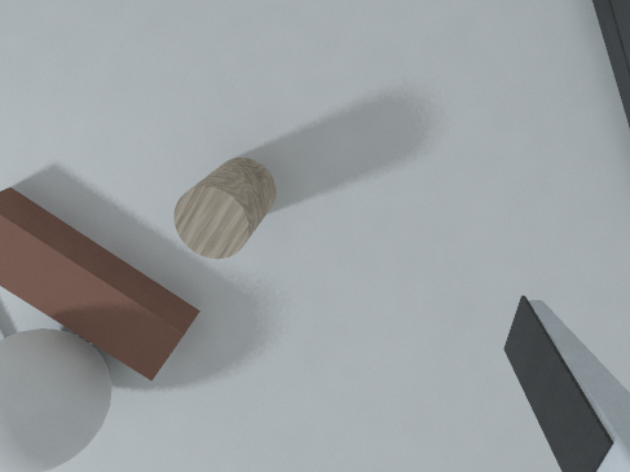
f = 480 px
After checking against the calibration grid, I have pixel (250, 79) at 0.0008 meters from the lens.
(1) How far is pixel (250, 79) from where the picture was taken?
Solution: I think there's been a mix-up: it looks like 0.158 meters, not 0.0008 meters.
